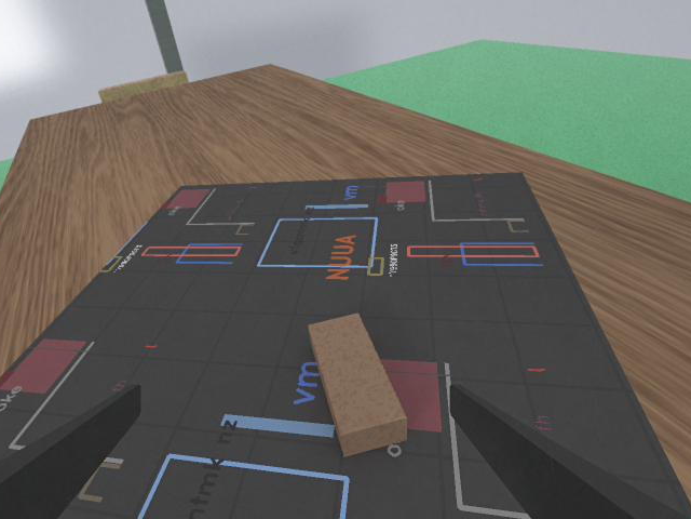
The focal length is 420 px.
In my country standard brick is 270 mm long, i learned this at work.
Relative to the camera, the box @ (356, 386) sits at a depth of 242 mm.
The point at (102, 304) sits 355 mm from the camera.
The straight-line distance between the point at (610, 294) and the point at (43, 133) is 1040 mm.
